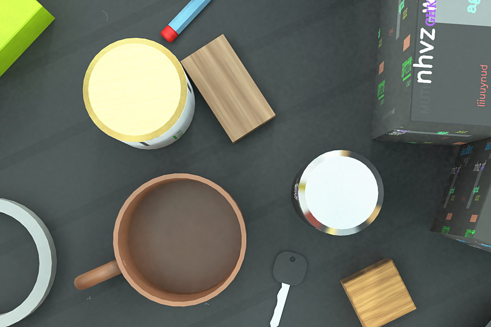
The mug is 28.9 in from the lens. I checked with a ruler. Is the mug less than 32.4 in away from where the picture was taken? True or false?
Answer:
True
